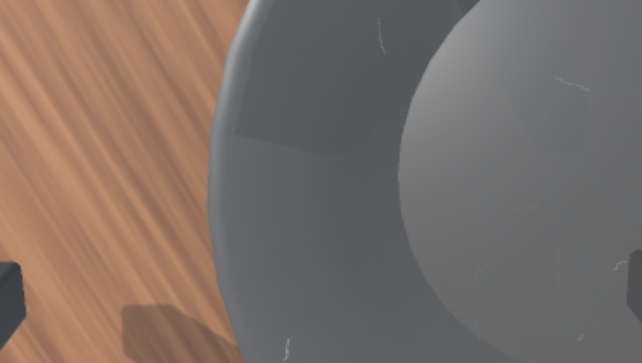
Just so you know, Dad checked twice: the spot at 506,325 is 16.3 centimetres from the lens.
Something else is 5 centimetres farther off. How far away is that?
That comes to 21.3 centimetres.
